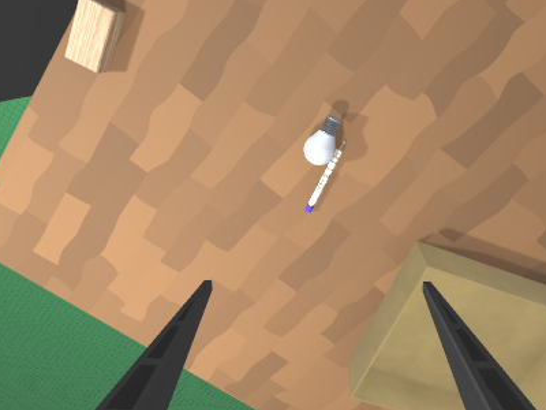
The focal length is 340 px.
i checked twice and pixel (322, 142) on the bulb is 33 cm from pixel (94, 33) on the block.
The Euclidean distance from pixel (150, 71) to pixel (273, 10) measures 20 cm.
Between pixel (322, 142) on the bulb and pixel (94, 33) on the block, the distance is 33 cm.
